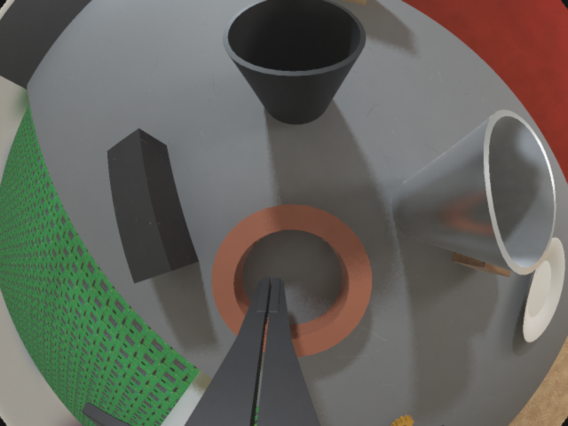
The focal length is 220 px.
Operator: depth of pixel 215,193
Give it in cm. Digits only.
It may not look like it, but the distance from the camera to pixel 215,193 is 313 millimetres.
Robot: 31.3
